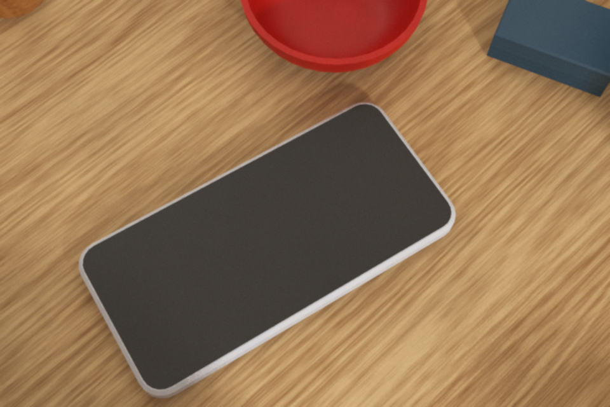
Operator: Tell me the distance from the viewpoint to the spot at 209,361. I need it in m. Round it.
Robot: ~0.33 m
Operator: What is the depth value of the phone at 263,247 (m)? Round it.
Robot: ~0.35 m
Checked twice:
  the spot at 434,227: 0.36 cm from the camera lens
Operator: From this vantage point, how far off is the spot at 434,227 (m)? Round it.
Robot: That 0.36 cm doesn't fit this picture. I'd estimate 0.36 m.
